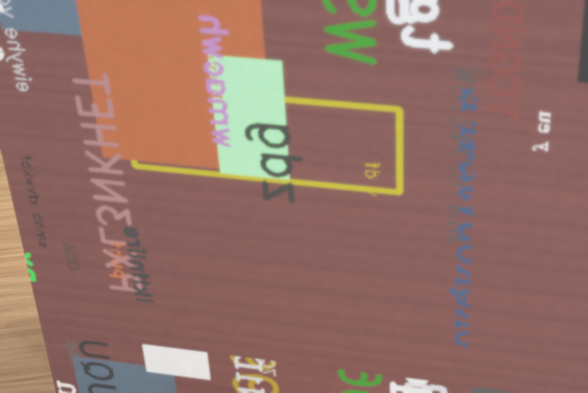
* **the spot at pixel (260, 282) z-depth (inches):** 9.7
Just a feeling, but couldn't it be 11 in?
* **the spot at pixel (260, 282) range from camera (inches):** 9.7
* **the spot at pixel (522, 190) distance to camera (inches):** 8.7
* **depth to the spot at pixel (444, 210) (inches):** 8.9
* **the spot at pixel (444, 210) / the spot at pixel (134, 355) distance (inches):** 3
